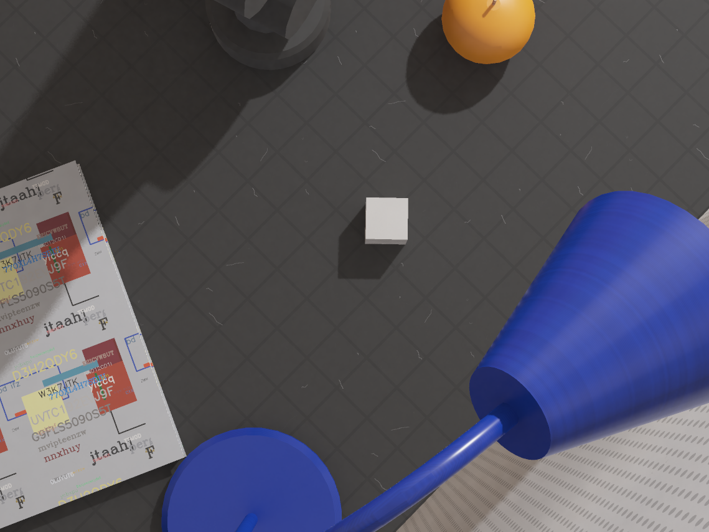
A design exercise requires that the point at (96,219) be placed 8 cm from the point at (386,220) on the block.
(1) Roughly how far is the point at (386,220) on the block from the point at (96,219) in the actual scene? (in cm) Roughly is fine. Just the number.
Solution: 21
